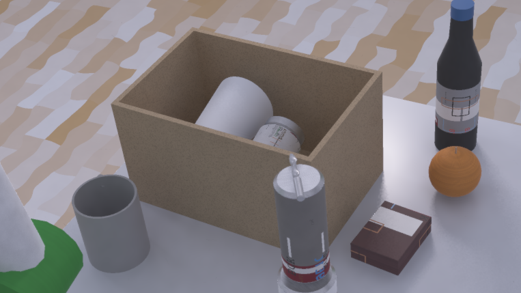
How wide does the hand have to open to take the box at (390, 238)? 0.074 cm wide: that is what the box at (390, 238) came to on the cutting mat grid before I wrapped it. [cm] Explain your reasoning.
0.074 cm can't be right, so I'll go by the picture.
Distance from the camera ≈ 124.9 cm
Opposite edges: (368, 220), (413, 254)
Apparent size = √((413 − 368)² + (254 − 220)²) = 56 px
Focal length ≈ 960 px
Real size = distance from the camera × apparent size / focal length = 124.9 × 56 / 960 = 7.3 cm
